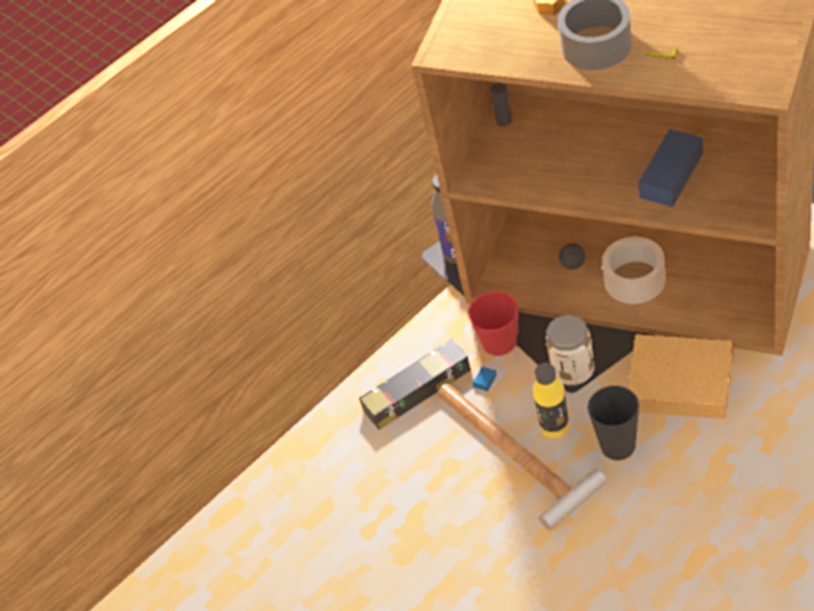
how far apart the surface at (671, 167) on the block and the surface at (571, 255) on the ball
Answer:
approx. 1 ft
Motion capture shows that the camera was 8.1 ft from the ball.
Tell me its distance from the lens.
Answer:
8.1 ft
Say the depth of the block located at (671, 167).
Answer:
approx. 7.3 ft
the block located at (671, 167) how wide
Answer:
approx. 0.2 ft
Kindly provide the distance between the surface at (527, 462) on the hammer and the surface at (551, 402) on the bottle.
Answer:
approx. 0.3 ft
